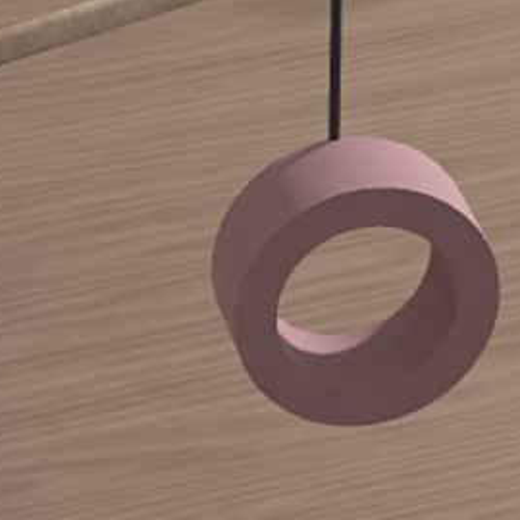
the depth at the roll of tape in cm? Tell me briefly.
Measured from the camera, the roll of tape is 77 centimeters away.
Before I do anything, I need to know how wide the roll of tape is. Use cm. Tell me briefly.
The width across the roll of tape works out to 4.6 centimeters.
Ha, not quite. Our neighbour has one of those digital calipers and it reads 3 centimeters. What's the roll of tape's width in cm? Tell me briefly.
Measured across, the roll of tape comes to 3 centimeters.
